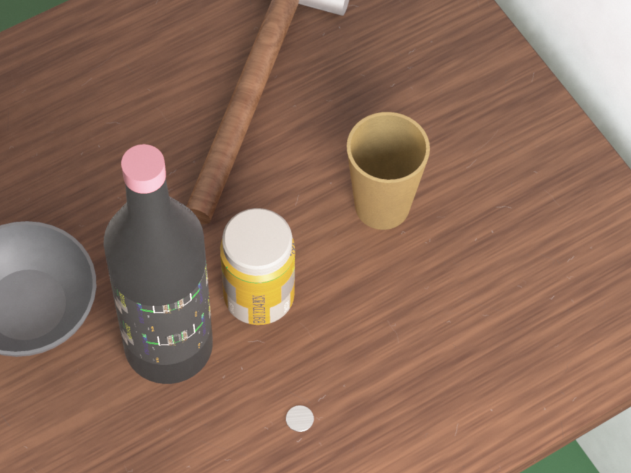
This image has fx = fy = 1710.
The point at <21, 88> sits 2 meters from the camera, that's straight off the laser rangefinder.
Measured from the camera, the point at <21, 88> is 2 meters away.
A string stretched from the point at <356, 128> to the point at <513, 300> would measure 0.26 meters.
